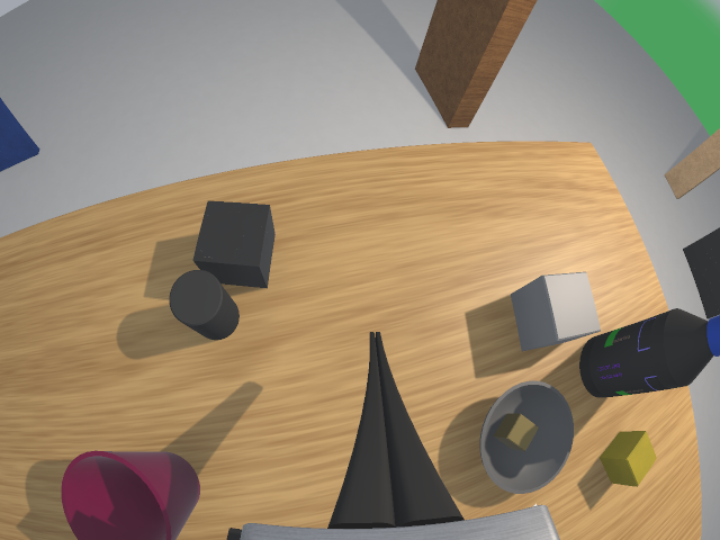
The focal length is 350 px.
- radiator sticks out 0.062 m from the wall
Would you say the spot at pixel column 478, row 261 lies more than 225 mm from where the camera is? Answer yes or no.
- Yes
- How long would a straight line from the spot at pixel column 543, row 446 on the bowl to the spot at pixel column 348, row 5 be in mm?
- 2412 mm
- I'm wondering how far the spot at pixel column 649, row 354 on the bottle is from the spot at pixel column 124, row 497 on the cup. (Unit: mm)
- 407 mm
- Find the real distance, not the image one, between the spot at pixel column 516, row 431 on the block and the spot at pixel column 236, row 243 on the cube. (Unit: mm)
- 252 mm
